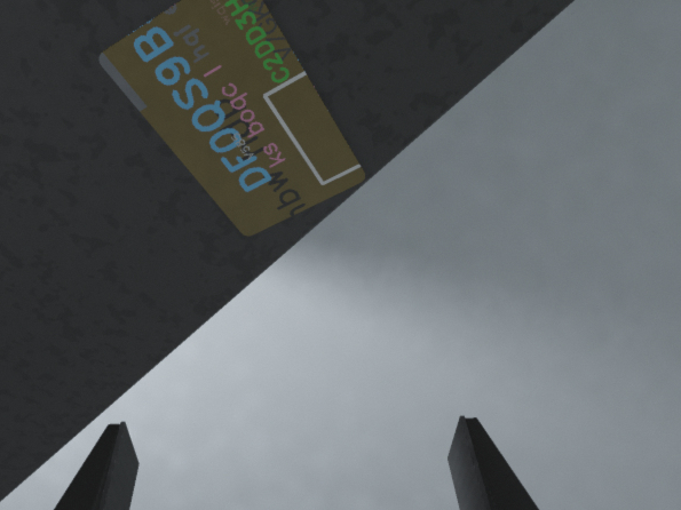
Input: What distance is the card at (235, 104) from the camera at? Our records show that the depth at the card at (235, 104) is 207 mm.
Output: 207 mm.
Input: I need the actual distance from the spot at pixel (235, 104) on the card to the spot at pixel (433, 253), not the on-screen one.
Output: 994 mm.
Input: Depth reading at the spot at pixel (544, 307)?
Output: 1317 mm.
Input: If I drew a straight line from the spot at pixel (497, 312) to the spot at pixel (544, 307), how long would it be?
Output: 104 mm.
